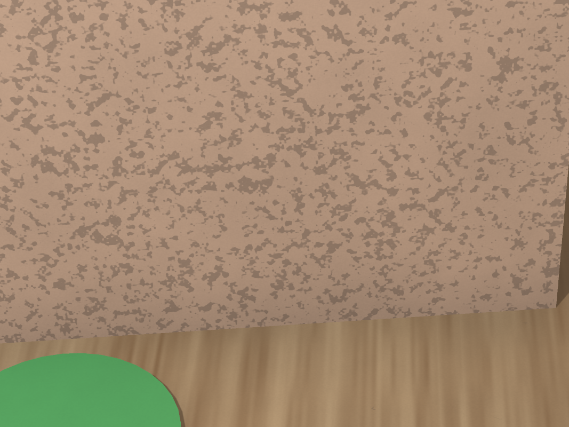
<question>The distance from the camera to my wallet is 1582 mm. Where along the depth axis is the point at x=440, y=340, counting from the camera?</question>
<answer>Roughly 650 mm.</answer>
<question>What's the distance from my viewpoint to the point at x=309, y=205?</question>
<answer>It's about 624 mm away.</answer>
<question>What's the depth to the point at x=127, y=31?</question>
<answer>Depth: 571 mm.</answer>
